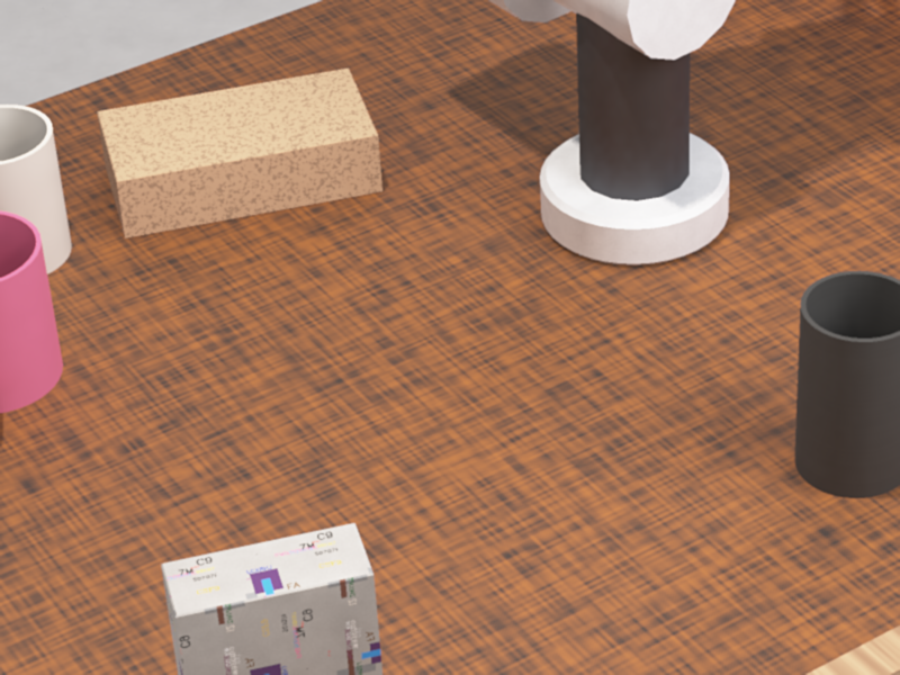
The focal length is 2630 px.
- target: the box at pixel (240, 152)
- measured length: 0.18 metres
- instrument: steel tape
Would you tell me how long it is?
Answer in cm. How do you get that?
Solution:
Real size = 18.0 cm (your figure)
There's nothing to calculate: the length is 18.0 cm.
